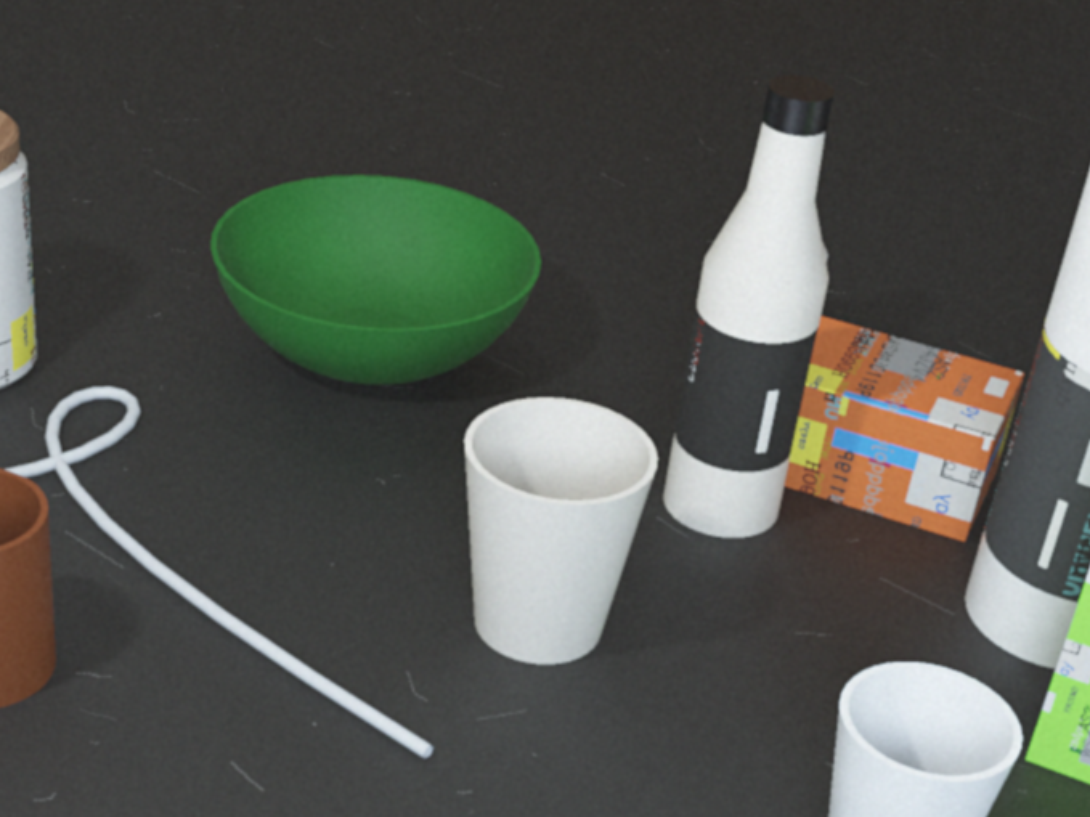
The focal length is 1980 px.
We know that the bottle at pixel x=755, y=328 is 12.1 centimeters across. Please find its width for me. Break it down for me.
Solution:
True span ≈ 12.1 cm, as given
So the width is 12.1 cm.
